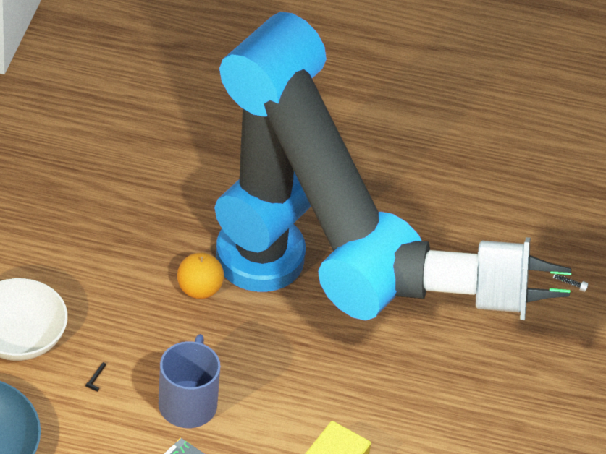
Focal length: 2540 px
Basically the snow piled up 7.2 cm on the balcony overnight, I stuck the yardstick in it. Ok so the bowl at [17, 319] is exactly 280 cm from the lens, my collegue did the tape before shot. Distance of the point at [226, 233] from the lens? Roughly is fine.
approximately 282 cm

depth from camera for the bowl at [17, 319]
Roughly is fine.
280 cm

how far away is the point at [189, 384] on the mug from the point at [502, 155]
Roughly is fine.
approximately 51 cm

